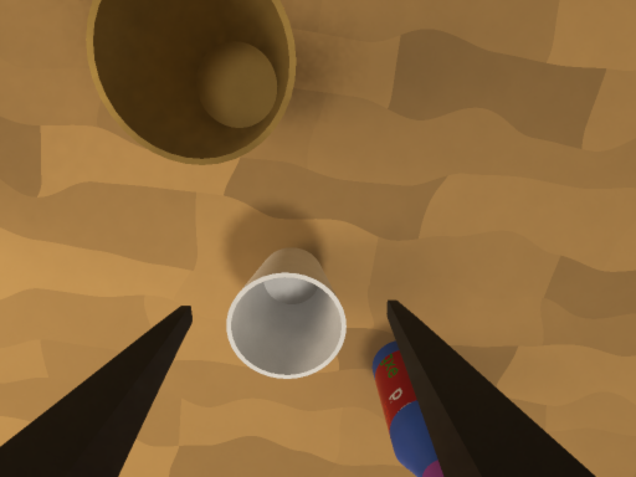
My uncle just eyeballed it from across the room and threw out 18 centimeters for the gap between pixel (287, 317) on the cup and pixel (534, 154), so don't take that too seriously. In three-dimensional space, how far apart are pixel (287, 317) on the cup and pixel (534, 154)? Approximately 23.6 centimeters
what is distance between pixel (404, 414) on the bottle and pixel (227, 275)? Approximately 17.5 centimeters
